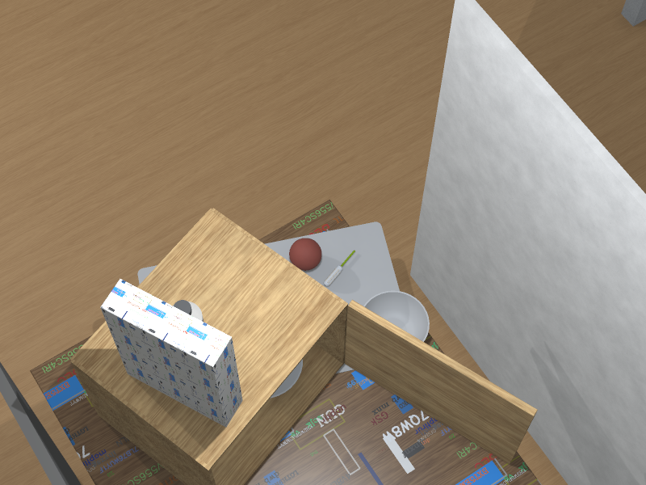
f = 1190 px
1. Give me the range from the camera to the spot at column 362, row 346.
2.21 meters.
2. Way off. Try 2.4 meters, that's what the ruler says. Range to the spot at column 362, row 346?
2.4 meters.
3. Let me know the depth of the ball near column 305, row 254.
2.59 meters.
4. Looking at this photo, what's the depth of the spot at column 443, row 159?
2.83 meters.
